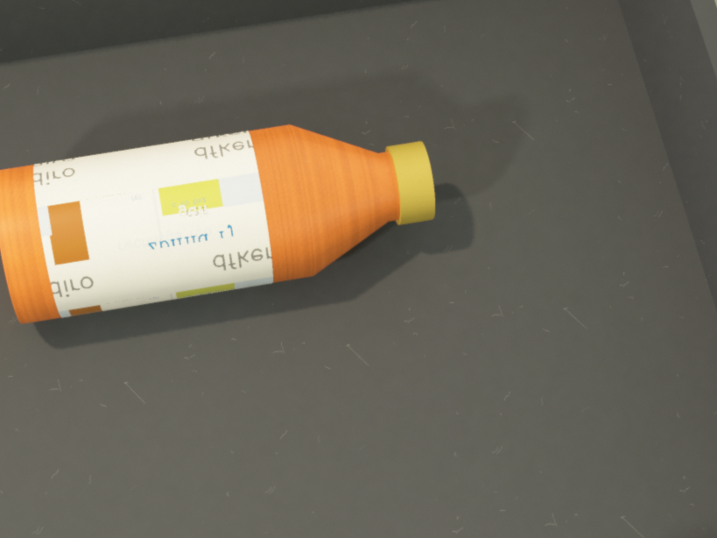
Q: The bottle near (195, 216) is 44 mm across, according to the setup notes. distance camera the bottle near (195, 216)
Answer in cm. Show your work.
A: Physical span = 4.4 cm (given)
Opposite edges: (204, 138), (228, 289)
Span in pixels = √((228 − 204)² + (289 − 138)²) = 153 px
Focal length ≈ 1580 px
Depth = focal length × physical span / span in pixels = 1580 × 4.4 / 153 = 45.4 cm
